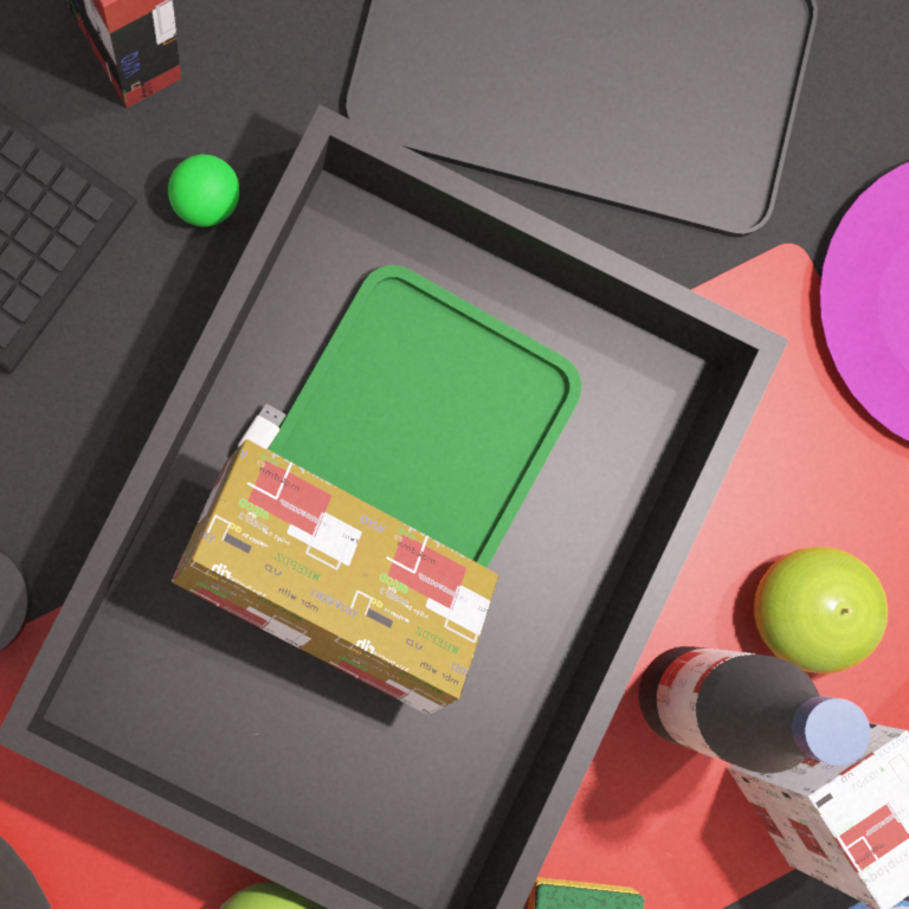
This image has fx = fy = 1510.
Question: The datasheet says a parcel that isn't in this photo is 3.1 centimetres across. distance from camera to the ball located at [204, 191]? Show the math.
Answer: Real size ≈ 4.1 cm
Edges: (168, 190), (238, 190)
Apparent size = 238 − 168 = 70 px
Distance = focal length × real size ÷ apparent size = 1510 × 4.1 ÷ 70 = 88.4 cm
